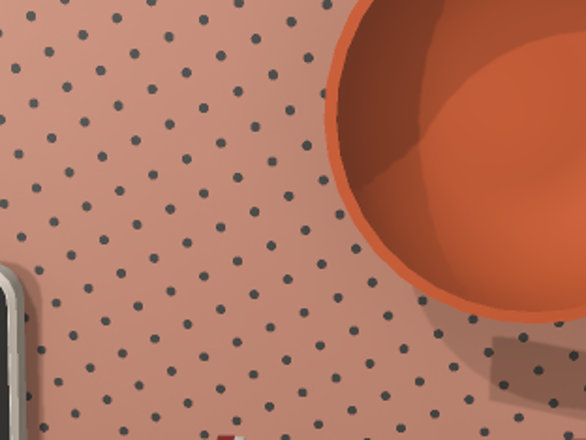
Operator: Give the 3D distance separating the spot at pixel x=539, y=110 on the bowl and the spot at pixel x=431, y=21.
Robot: Roughly 3.9 centimeters
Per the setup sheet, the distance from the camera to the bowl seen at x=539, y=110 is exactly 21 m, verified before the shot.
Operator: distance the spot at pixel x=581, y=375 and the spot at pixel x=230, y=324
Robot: Roughly 10.4 centimeters
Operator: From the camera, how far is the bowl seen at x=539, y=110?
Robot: I think there's been a mix-up: it looks like 20.7 centimeters, not 21 m.
